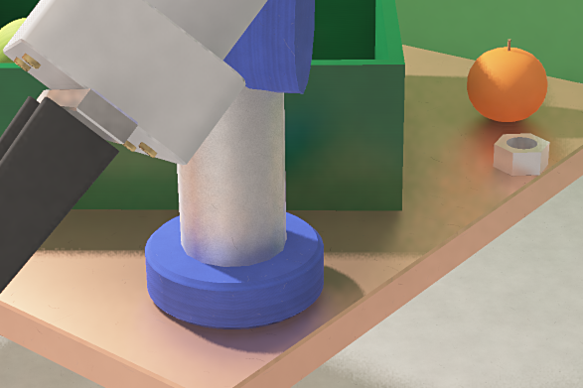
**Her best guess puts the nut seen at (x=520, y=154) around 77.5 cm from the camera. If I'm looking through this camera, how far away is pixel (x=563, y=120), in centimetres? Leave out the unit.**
118.5

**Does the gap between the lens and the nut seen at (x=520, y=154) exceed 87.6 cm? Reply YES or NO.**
YES

